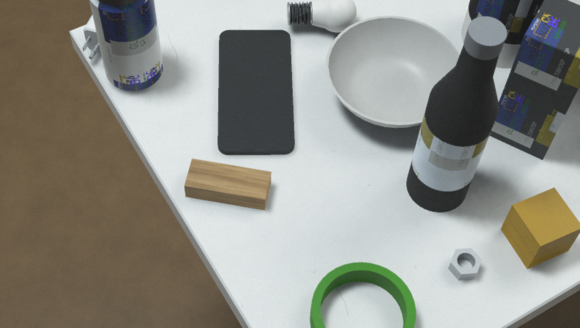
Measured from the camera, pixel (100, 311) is 168.6 centimetres away.
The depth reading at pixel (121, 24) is 84.7 centimetres.
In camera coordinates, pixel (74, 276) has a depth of 172.3 centimetres.
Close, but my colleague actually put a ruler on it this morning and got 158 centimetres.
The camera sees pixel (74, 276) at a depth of 158 centimetres.
